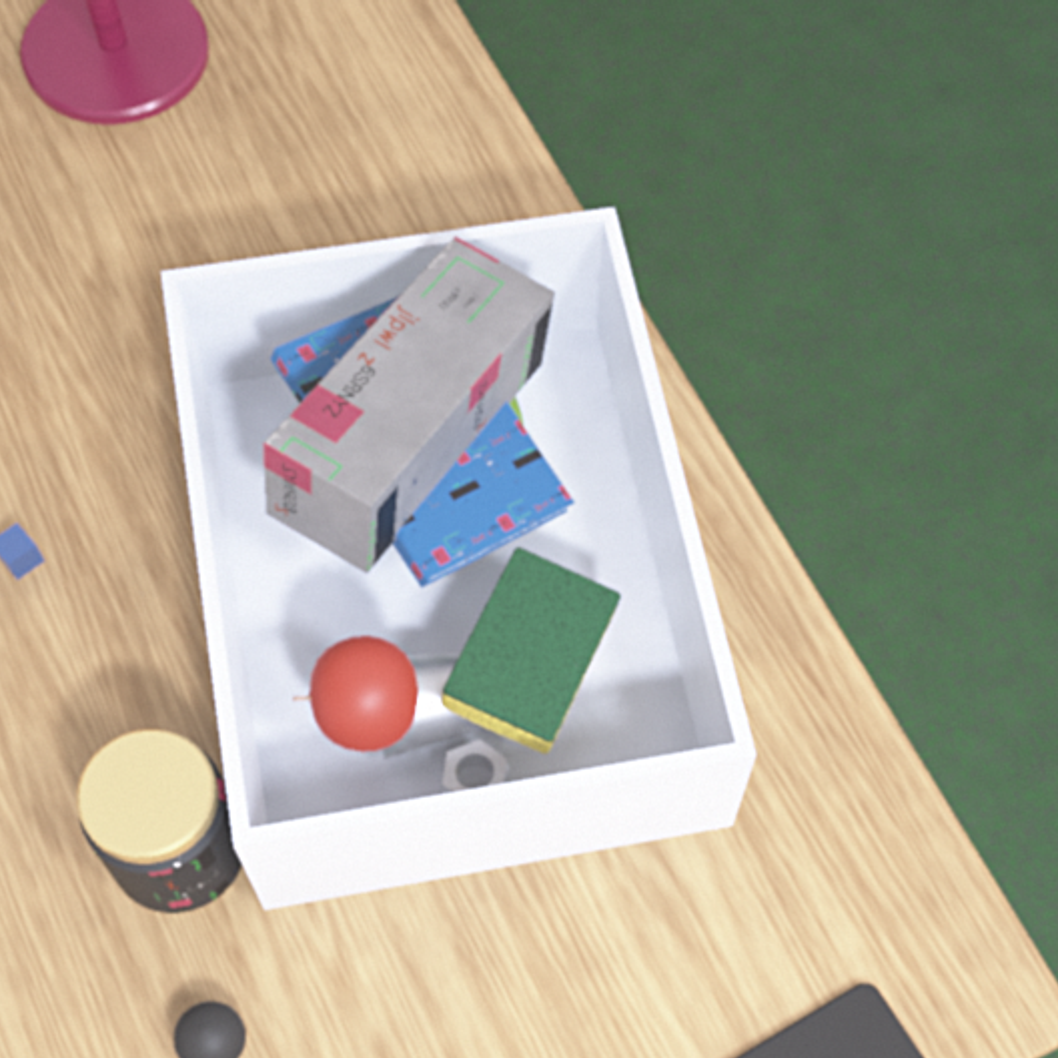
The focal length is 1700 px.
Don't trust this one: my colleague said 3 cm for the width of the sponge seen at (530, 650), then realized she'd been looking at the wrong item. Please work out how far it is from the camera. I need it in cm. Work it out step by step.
True size ≈ 7.4 cm
Opposite edges: (475, 623), (584, 675)
Size in the image = sqrt((584 - 475)^2 + (675 - 623)^2) = 121 px
Distance = focal length * true size / size in the image = 1700 * 7.4 / 121 = 104.0 cm
